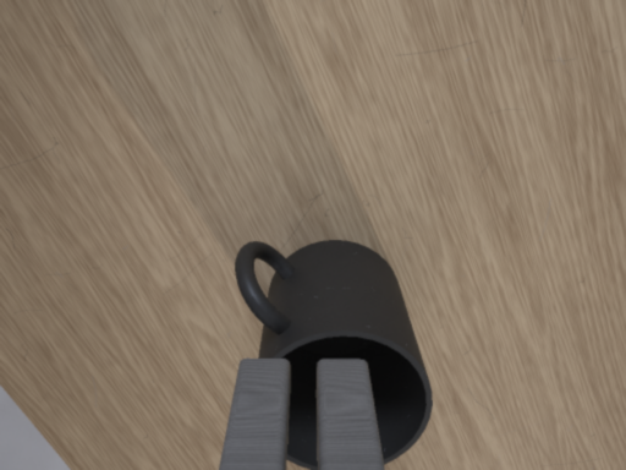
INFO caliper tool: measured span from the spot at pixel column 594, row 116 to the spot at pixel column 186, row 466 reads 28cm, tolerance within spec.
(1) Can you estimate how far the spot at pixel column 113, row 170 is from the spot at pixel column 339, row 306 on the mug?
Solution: approx. 12.1cm
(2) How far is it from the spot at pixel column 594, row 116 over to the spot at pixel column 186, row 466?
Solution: 28cm
